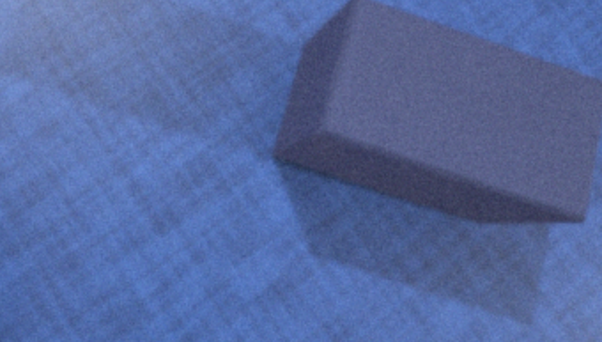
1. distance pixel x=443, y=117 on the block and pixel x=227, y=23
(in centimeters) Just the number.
8.1
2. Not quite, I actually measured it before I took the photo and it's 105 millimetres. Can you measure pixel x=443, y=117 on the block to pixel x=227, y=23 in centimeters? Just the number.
10.5
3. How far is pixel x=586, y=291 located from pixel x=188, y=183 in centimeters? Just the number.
18.2
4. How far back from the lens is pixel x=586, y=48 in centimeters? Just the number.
32.4
